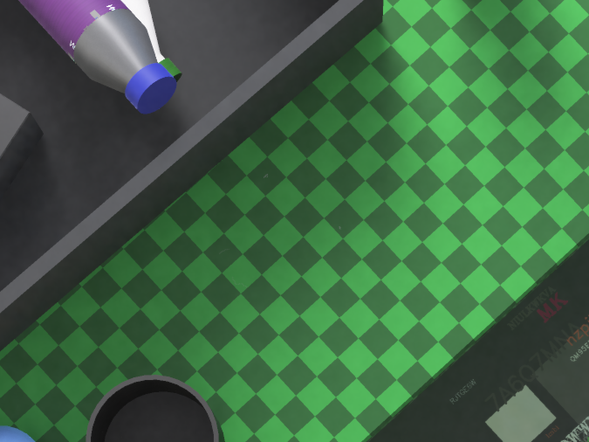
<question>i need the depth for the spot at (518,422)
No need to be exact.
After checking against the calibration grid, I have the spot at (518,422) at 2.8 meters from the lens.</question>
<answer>2.8 meters</answer>
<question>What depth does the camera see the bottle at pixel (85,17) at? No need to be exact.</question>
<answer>2 meters</answer>
